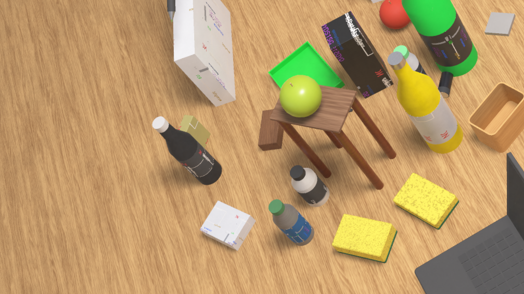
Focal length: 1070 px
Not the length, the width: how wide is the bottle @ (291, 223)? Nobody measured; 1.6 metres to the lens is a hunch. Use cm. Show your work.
Depth ≈ 213.3 cm
Opposite edges: (281, 230), (299, 213)
Span in pixels = √((299 − 281)² + (230 − 213)²) = 25 px
Physical span = depth × span in pixels / focal length = 213.3 × 25 / 1070 = 5.0 cm
